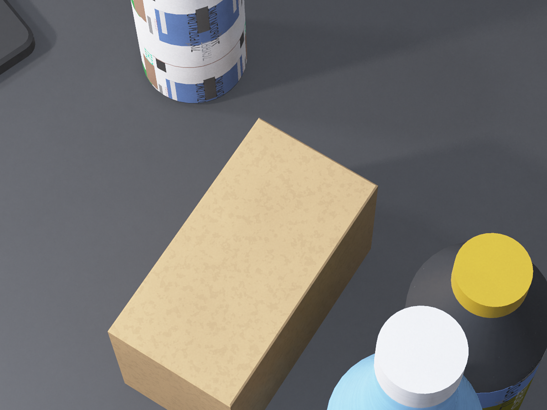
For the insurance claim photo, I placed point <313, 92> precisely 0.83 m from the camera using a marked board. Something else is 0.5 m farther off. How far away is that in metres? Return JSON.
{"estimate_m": 1.33}
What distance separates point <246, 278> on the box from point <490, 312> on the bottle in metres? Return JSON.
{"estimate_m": 0.124}
